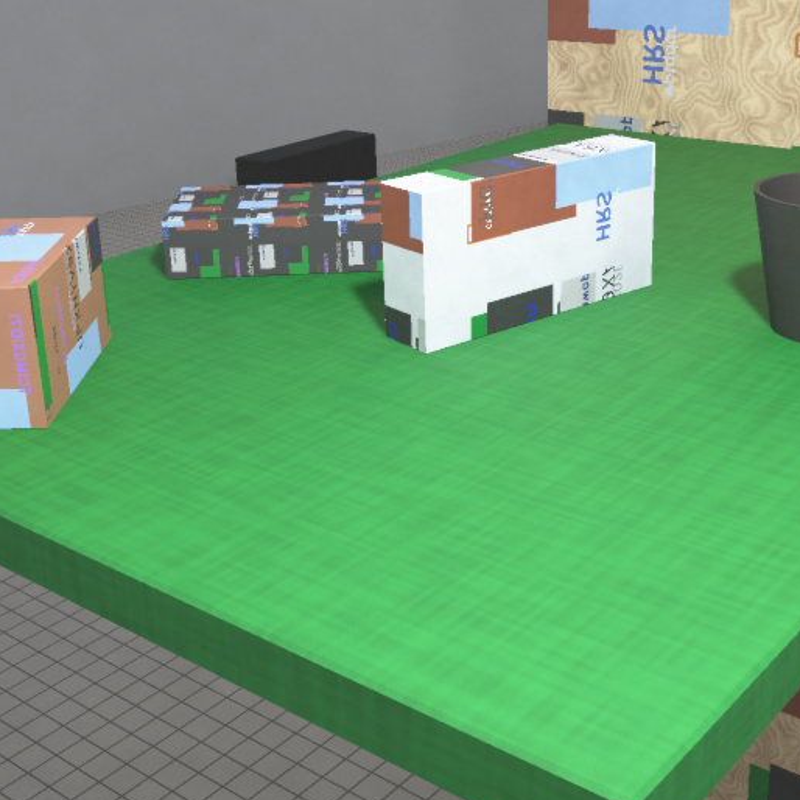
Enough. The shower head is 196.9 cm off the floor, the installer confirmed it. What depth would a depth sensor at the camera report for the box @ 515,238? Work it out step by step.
Real size ≈ 9.6 cm
Edges: (503, 157), (536, 319)
Size in pixels = √((536 - 503)² + (319 - 157)²) = 165 px
Focal length ≈ 1300 px
Depth = focal length · real size / size in pixels = 1300 · 9.6 / 165 = 75.6 cm
